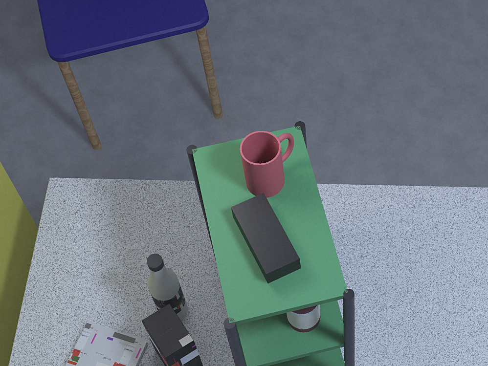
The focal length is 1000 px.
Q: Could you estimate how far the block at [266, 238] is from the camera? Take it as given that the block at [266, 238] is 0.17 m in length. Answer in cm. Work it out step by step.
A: True span = 17.0 cm (your figure)
Edge pixels: (246, 200), (286, 275)
Span in pixels = √((286 − 246)² + (275 − 200)²) = 85 px
Distance = focal length × true span ÷ span in pixels = 1000 × 17.0 ÷ 85 = 200.0 cm
